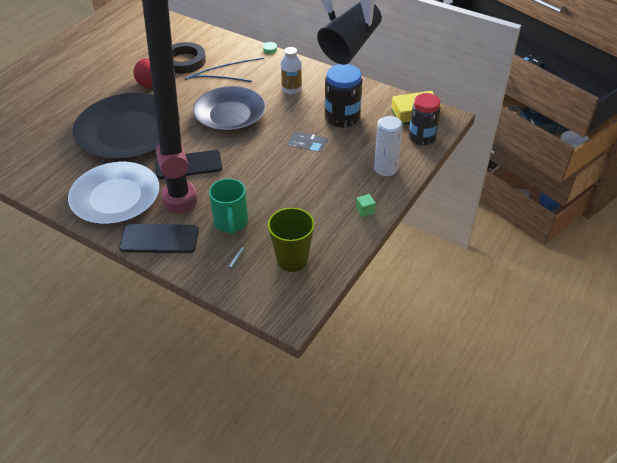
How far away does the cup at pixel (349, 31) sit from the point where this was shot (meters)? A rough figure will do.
1.3 m
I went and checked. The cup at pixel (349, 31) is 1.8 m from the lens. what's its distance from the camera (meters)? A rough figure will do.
1.8 m
